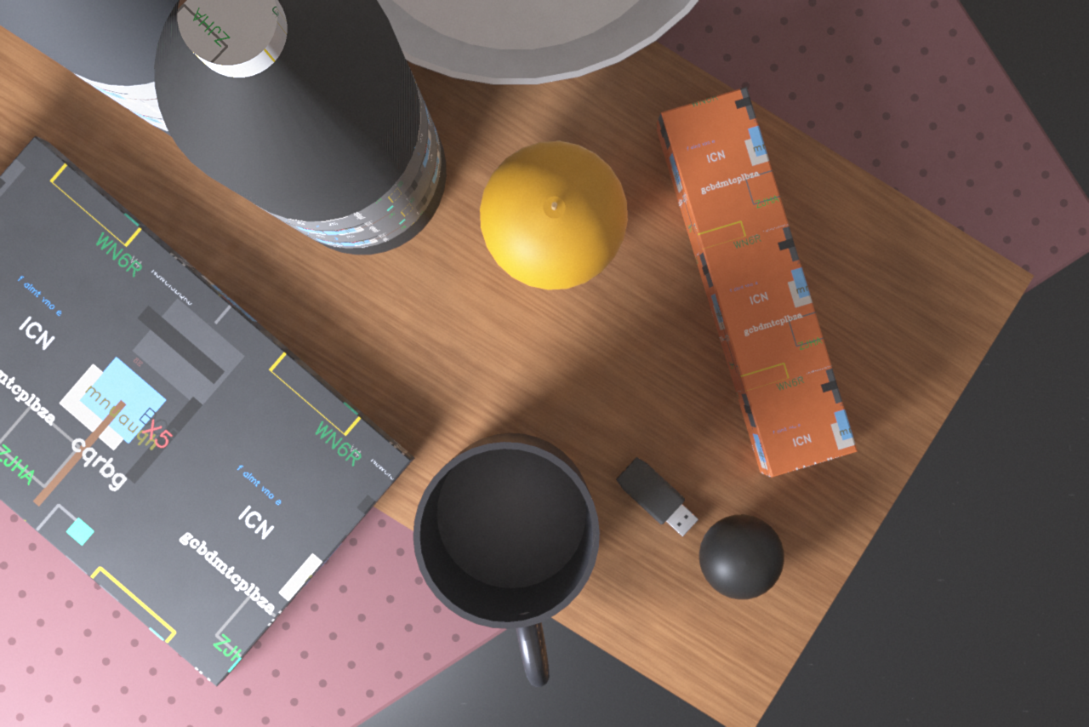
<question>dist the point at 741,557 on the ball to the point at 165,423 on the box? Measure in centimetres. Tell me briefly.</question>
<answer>About 29.7 centimeters.</answer>
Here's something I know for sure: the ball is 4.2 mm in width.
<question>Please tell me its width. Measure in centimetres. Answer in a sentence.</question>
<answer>It looks closer to 4.2 centimeters, so I'd double-check that 4.2 mm.</answer>
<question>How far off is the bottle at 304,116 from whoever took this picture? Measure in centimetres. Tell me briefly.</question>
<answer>Estimated at 46.1 centimeters.</answer>
